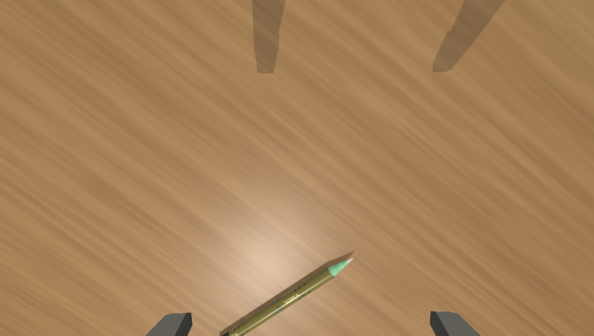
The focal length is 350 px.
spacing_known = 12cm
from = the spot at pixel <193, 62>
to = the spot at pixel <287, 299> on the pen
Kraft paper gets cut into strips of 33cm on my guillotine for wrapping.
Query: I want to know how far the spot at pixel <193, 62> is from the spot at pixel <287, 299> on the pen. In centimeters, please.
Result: According to the information above, 12cm.
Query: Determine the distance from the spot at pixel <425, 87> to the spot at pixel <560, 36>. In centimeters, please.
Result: 5.6cm
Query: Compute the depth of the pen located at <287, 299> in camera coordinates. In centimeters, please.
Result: The depth is 17.3cm.
